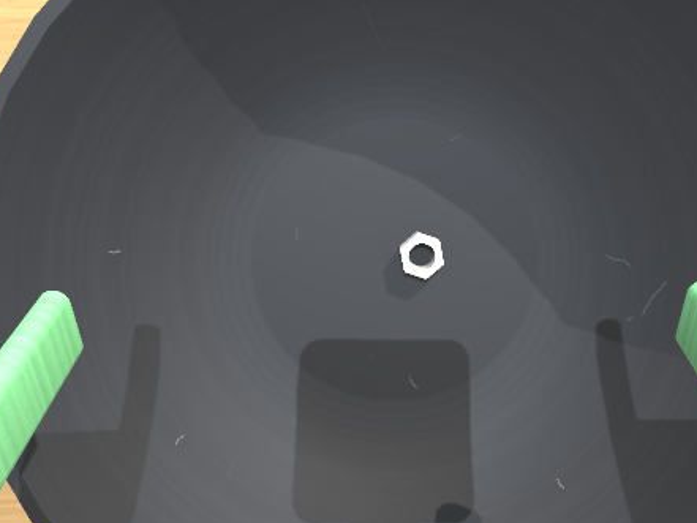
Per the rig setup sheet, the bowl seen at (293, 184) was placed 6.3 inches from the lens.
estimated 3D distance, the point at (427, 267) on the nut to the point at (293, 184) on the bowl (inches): 1.5
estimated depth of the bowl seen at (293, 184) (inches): 6.3
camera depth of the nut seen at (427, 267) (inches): 6.2
